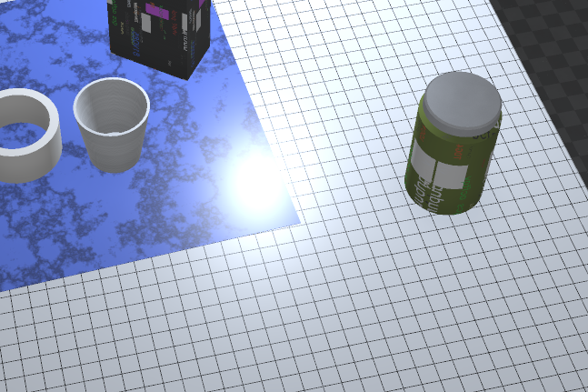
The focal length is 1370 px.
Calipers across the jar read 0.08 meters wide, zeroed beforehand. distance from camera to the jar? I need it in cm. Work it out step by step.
Real span: about 8.0 cm (from the question)
Opposite edges: (412, 135), (493, 151)
Span in the image = sqrt((493 - 412)^2 + (151 - 135)^2) = 83 px
Distance from the camera = focal length * real span / span in the image = 1370 * 8.0 / 83 = 132.0 cm
